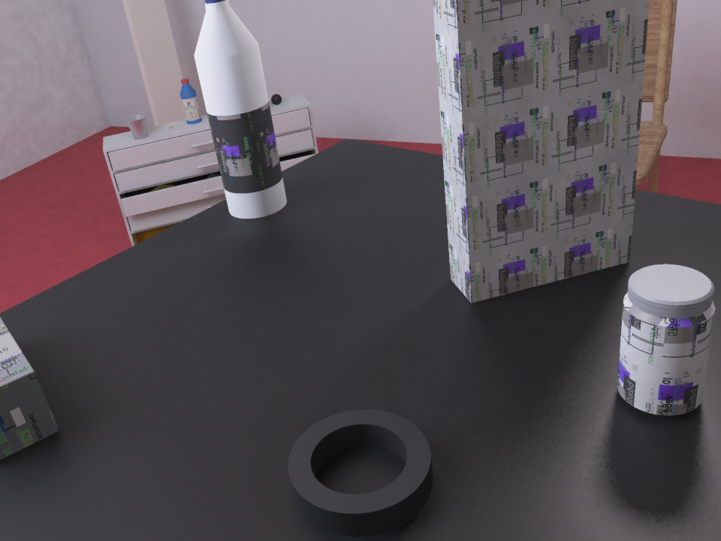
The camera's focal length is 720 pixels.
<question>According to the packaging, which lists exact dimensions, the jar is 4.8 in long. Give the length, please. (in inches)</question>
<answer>4.8 in</answer>
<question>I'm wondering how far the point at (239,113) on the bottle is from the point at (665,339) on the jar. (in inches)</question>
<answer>24.6 in</answer>
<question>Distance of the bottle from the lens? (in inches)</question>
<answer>38.7 in</answer>
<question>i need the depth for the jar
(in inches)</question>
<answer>21.7 in</answer>
